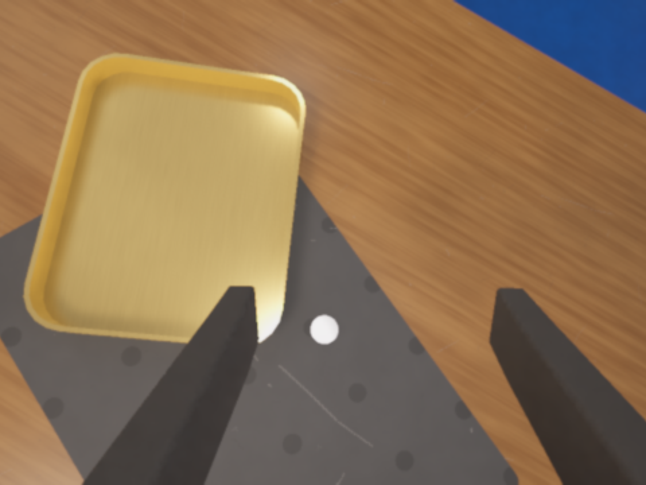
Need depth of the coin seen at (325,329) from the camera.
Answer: 348 millimetres.
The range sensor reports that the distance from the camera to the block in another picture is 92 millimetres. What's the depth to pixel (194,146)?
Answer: 373 millimetres.
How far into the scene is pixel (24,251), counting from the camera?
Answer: 343 millimetres.
